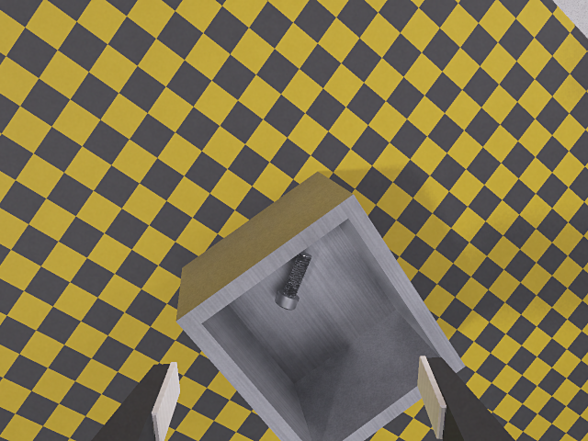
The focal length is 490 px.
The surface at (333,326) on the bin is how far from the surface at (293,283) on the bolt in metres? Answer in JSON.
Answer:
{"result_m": 0.042}
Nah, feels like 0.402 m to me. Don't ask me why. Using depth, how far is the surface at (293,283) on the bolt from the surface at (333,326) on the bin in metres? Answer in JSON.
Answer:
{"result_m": 0.042}
